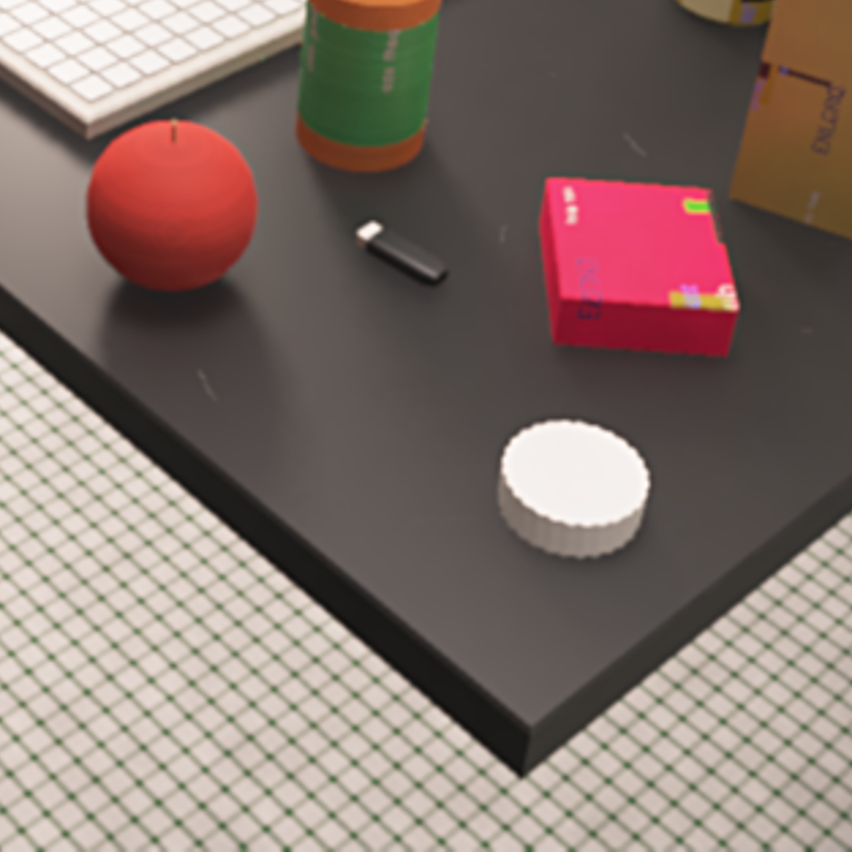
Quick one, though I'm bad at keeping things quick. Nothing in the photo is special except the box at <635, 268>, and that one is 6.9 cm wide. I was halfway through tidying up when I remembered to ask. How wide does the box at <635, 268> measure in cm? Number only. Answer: 6.9
